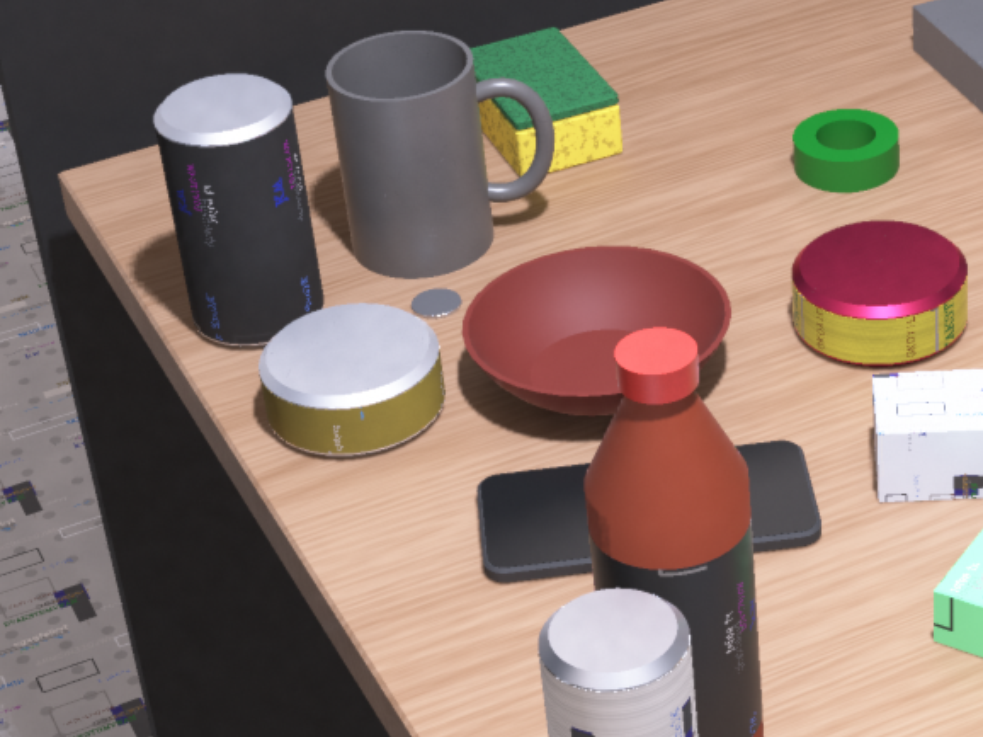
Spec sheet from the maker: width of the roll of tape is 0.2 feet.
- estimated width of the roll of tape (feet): 0.2
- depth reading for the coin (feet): 4.9
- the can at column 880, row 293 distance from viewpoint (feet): 4.6
